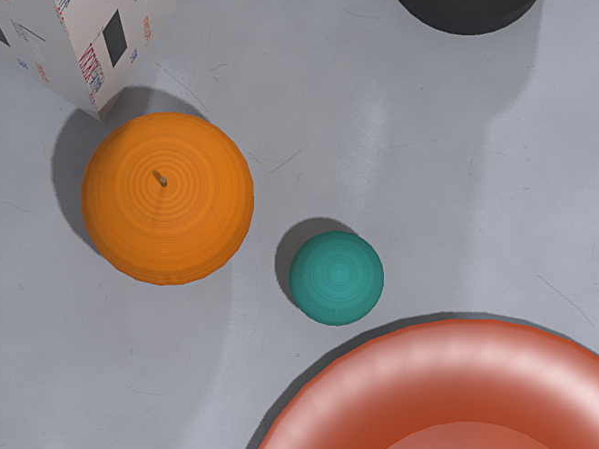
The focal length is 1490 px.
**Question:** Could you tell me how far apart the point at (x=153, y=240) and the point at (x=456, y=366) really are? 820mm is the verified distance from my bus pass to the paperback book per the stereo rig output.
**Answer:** That's roughly 153mm.

